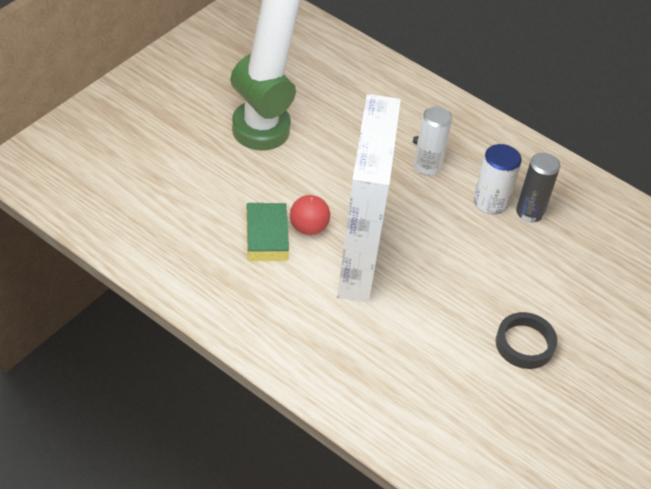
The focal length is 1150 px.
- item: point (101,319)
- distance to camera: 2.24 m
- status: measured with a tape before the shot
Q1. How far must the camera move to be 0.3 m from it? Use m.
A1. That would be 1.94 m.

